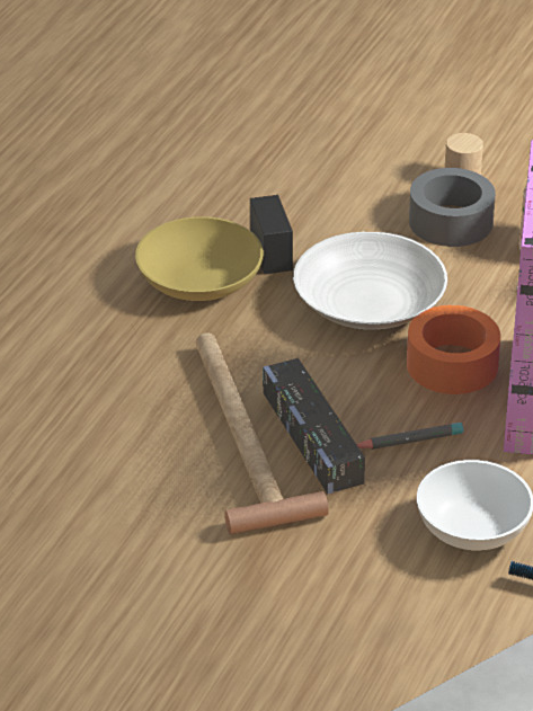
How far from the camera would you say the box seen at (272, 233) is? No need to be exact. 2.6 m
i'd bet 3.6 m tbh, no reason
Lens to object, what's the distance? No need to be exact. 2.6 m
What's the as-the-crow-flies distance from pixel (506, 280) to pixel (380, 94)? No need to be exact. 0.5 m
